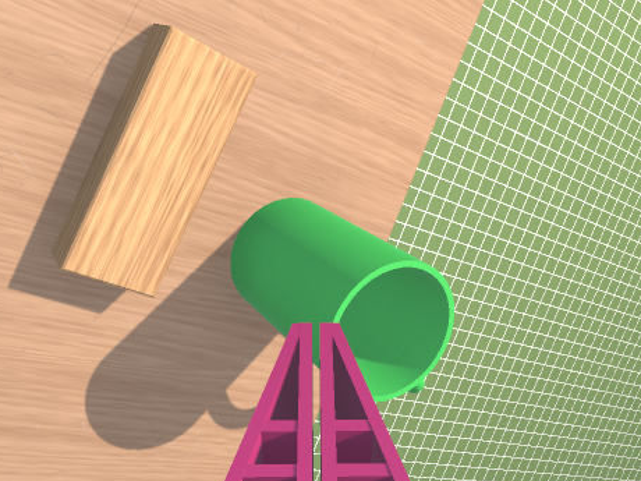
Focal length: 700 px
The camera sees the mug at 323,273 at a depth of 31 centimeters.
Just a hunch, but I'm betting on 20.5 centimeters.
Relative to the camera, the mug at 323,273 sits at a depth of 31 centimeters.
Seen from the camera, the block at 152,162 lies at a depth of 31.6 centimeters.
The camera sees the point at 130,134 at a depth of 30.7 centimeters.
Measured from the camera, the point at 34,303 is 33.7 centimeters away.
